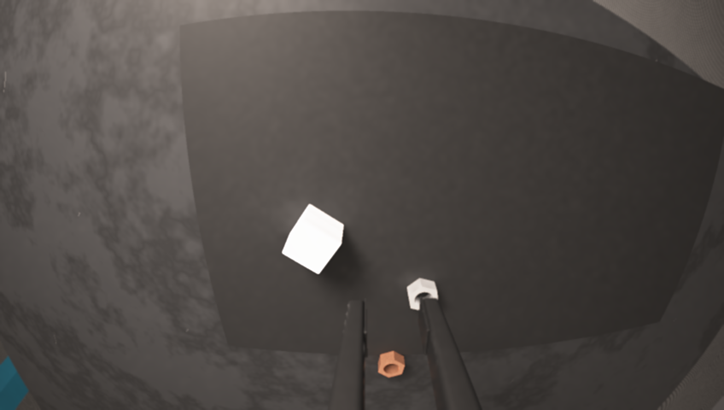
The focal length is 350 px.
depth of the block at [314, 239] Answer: Its depth is about 193 millimetres.
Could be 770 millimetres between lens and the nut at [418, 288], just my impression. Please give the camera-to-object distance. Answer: It's roughly 224 millimetres from the lens.
